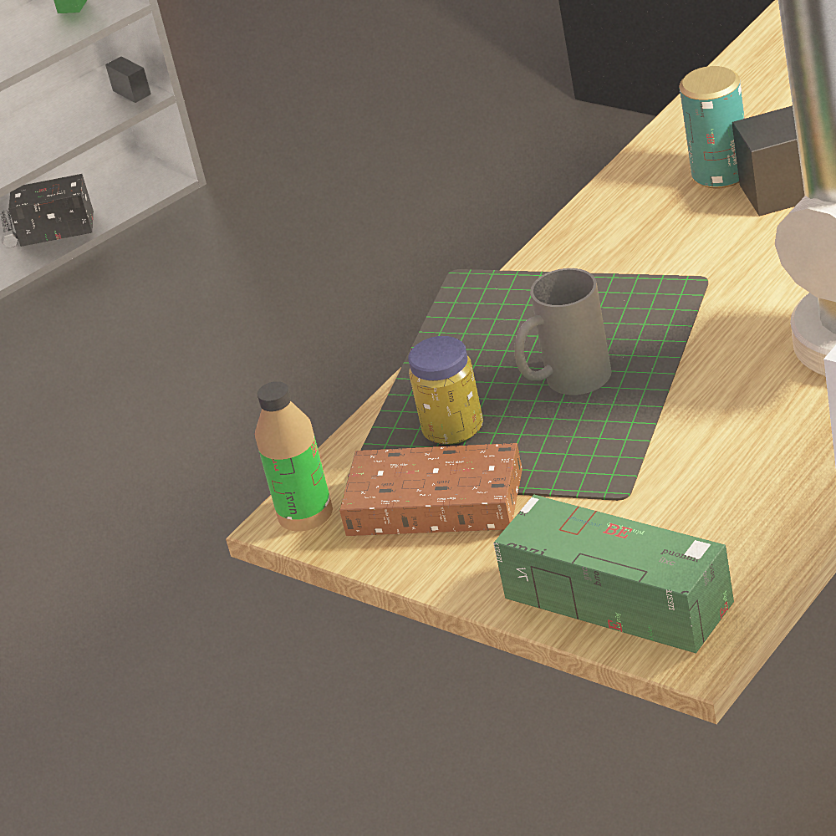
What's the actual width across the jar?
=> 0.2 feet
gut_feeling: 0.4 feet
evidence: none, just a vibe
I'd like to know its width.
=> 0.2 feet
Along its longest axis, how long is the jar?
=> 0.4 feet
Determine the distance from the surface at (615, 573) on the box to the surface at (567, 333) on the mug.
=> 1.2 feet
